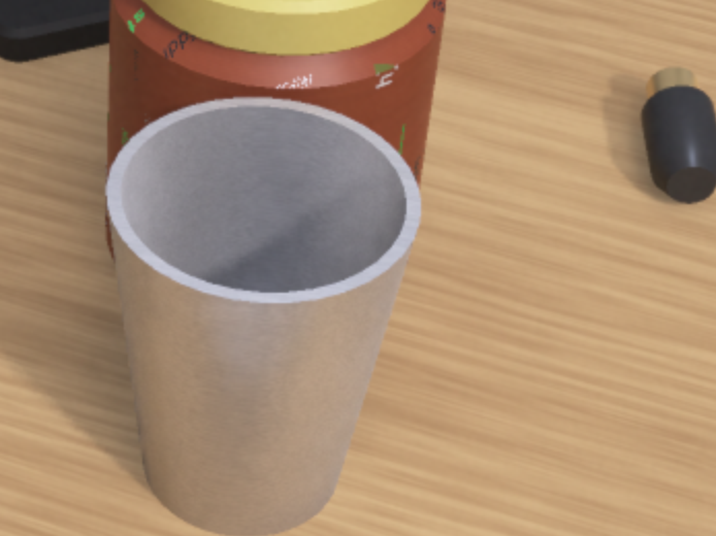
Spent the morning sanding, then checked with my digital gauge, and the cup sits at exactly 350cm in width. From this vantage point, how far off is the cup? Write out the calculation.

350cm can't be right, so I'll go by the picture.
Physical size ≈ 5.8 cm
Edge pixels: (116, 272), (376, 354)
Size in pixels = √((376 - 116)² + (354 - 272)²) = 273 px
Focal length ≈ 2210 px
Distance = focal length × physical size / size in pixels = 2210 × 5.8 / 273 = 47.0 cm
